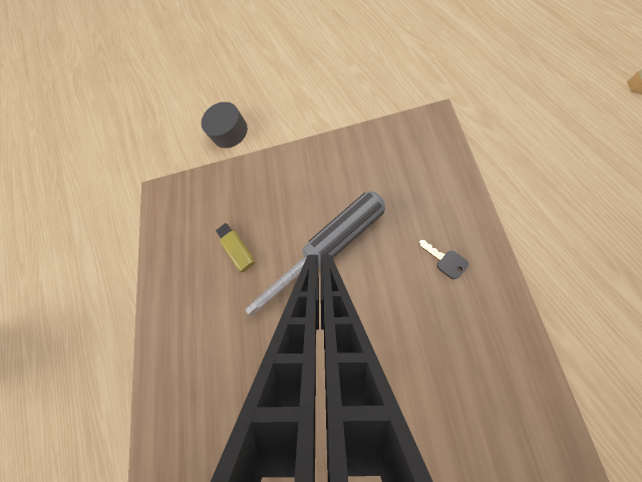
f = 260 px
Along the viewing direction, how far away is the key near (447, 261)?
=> 8.1 in
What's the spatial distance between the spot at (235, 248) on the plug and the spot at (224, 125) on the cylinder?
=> 5.1 in
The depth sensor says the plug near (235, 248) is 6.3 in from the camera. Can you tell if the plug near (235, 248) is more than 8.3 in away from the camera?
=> no
